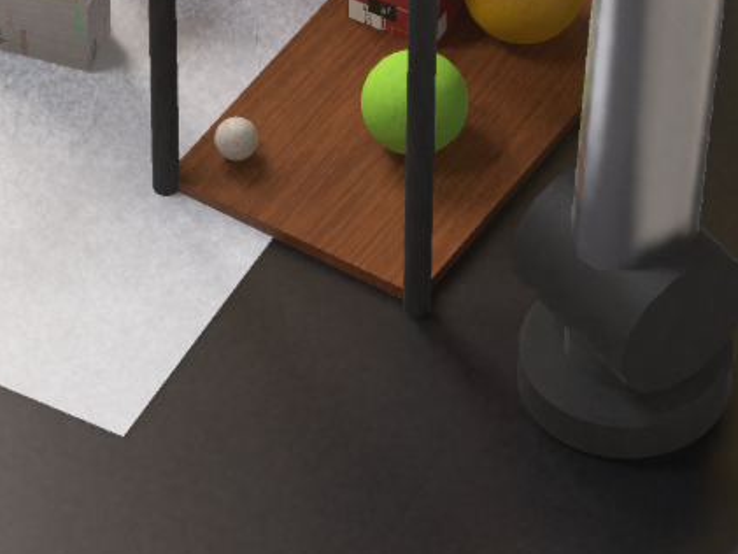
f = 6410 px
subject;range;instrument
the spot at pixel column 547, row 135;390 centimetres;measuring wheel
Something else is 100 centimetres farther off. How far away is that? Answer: 490 centimetres
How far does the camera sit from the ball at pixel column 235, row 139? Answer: 386 centimetres
